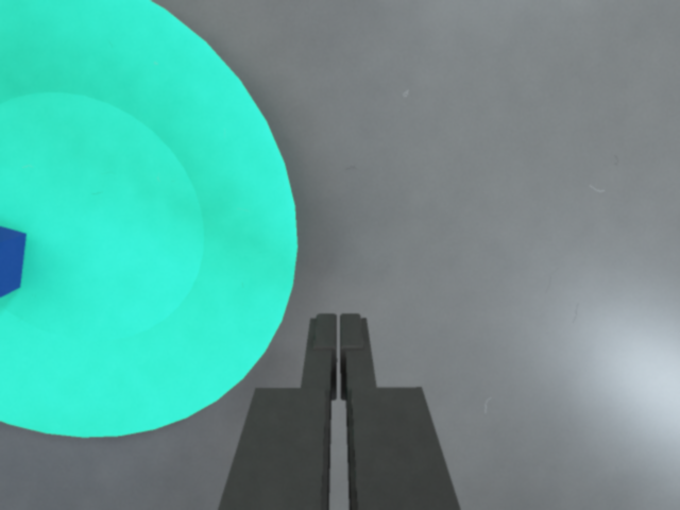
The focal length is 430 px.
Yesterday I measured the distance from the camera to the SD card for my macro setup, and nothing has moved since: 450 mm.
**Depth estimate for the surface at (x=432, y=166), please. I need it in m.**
Approx. 0.177 metres

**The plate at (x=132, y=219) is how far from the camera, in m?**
Approx. 0.177 metres

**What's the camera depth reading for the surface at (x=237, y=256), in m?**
Approx. 0.176 metres

